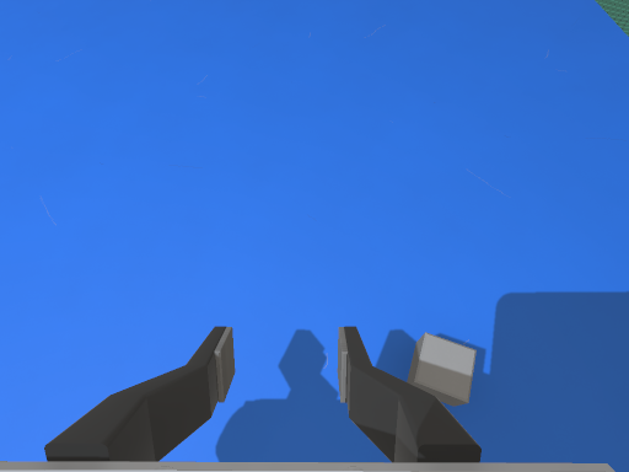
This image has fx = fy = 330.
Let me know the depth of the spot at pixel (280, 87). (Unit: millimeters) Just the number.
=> 246
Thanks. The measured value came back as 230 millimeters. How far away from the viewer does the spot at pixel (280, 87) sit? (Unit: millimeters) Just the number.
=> 230
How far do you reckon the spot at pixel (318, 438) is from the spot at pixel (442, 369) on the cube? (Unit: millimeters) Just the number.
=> 52
